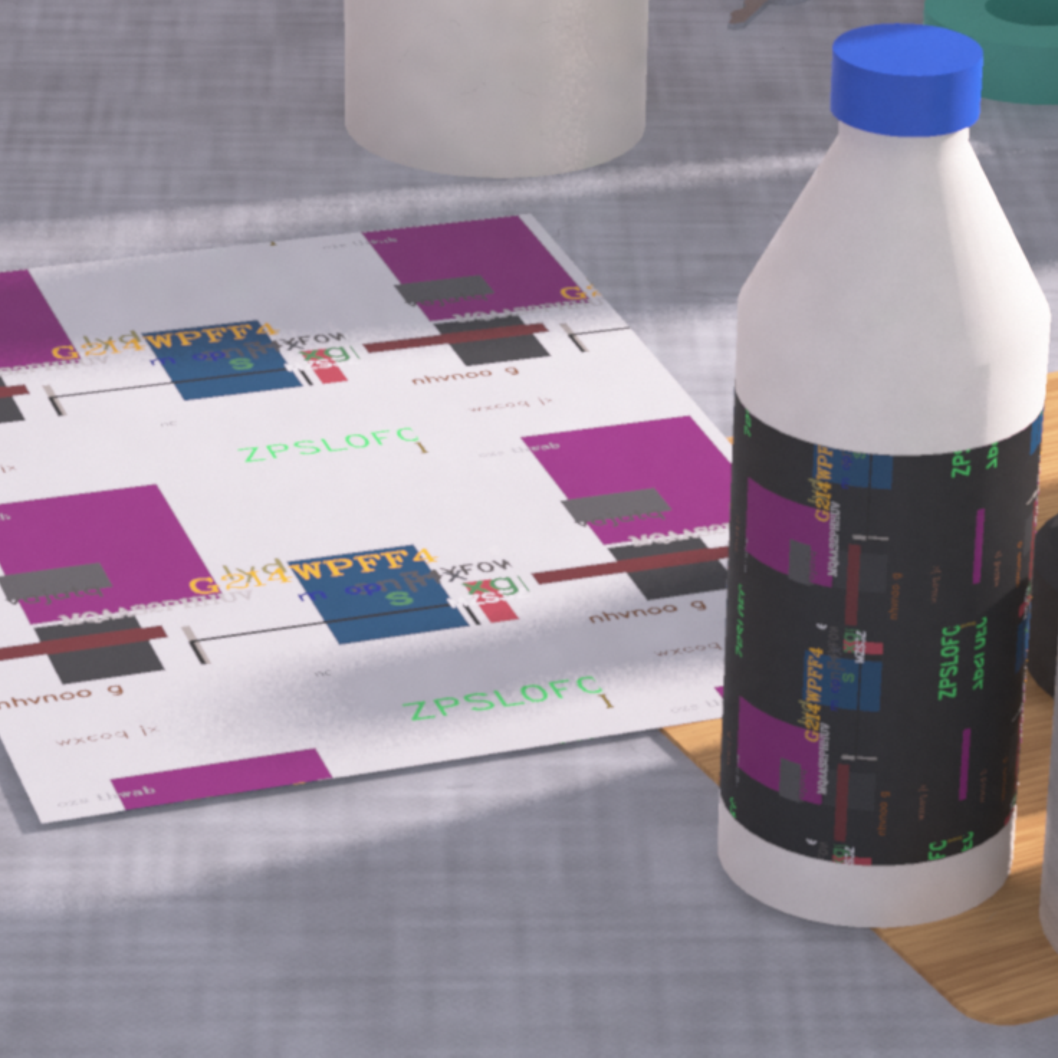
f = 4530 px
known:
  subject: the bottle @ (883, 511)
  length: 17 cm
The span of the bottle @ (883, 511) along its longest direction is 17 cm.
